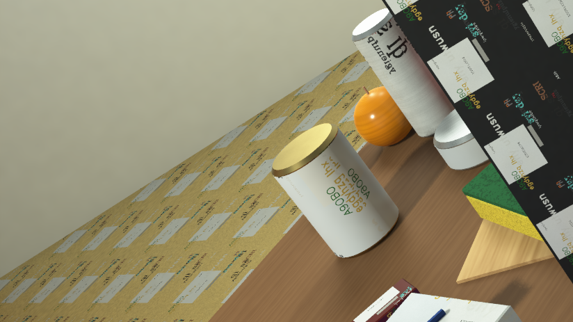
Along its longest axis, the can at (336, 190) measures 12.5cm.
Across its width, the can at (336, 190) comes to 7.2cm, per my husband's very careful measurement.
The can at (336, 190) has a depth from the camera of 95.9cm.
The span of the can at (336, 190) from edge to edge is 7.2cm.
